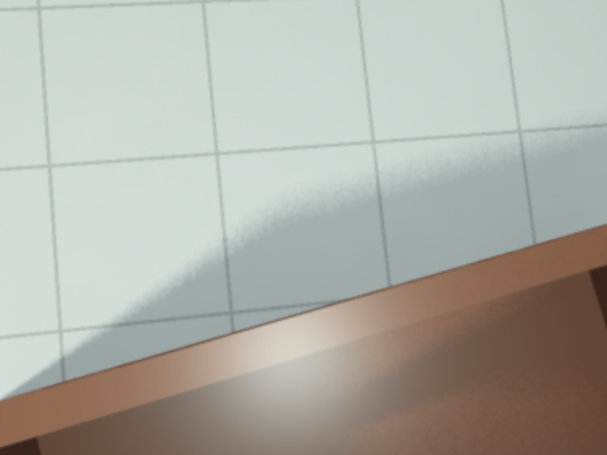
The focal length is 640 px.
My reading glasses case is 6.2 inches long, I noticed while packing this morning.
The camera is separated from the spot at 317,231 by 6.5 inches.
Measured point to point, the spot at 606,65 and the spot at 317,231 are 3.7 inches apart.
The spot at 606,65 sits 6.9 inches from the camera.
